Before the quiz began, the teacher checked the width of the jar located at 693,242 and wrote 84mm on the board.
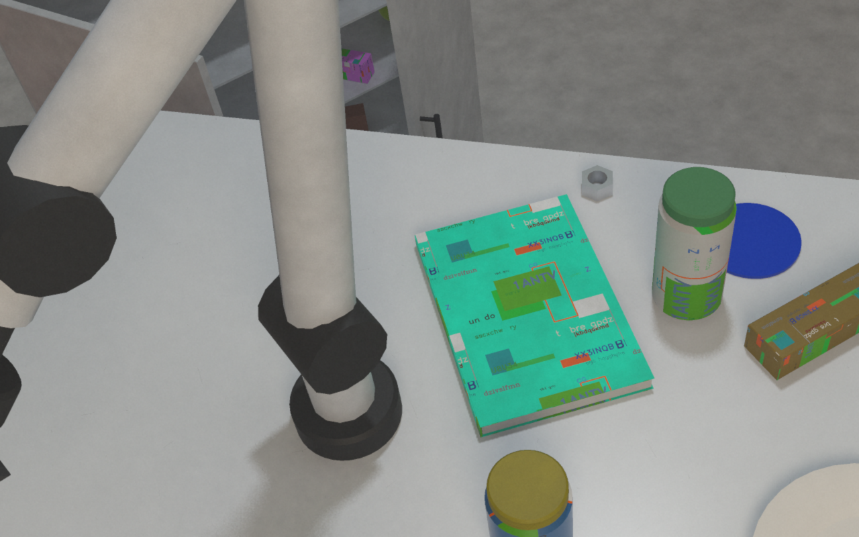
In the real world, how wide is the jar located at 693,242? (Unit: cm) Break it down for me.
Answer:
Actual size = 8.4 cm (as stated)
So the width is 8.4 cm.
